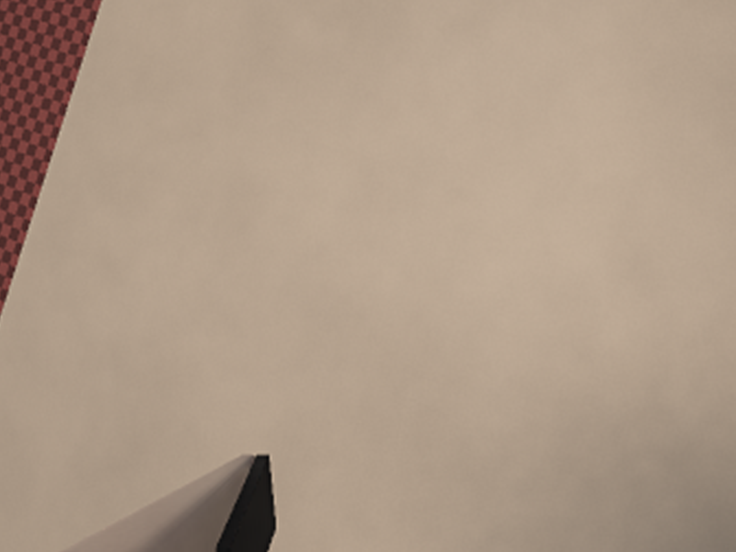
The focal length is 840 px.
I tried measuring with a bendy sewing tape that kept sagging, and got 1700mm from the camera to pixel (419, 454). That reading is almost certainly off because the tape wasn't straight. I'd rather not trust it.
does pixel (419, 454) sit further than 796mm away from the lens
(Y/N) N
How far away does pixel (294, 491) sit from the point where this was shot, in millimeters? 287mm
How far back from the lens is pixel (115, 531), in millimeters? 116mm
